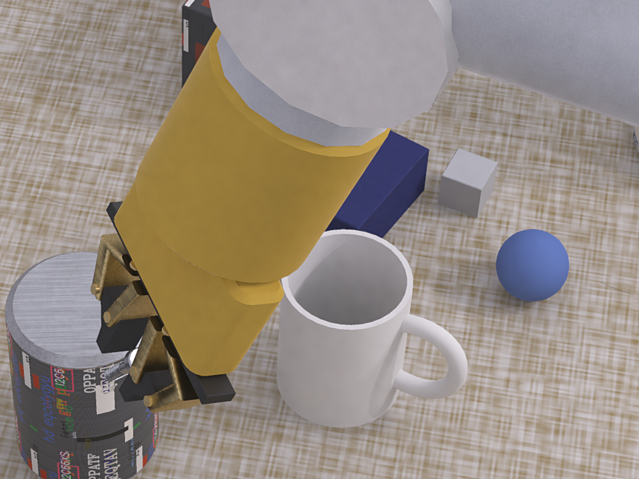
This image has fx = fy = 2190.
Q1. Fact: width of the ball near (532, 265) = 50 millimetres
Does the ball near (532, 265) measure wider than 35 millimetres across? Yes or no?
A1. Yes

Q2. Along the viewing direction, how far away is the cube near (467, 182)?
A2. 1589 millimetres

